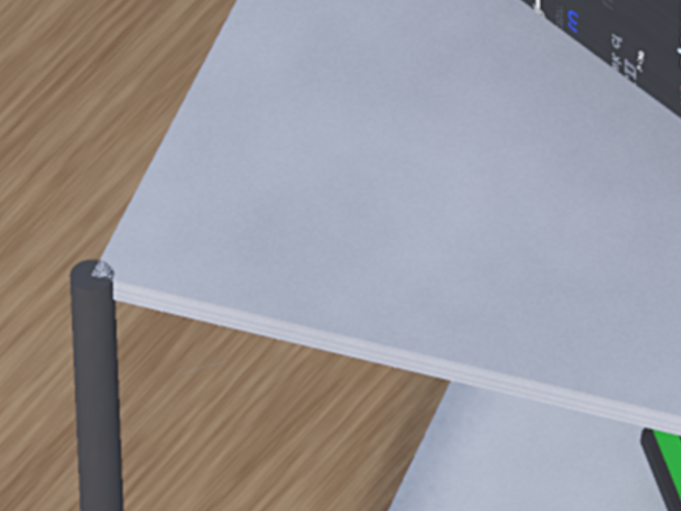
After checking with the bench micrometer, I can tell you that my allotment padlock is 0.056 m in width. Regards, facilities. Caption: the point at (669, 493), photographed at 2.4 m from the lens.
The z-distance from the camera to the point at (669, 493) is 2.4 m.
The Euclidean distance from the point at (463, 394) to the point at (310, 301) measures 0.4 m.
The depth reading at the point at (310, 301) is 2.1 m.
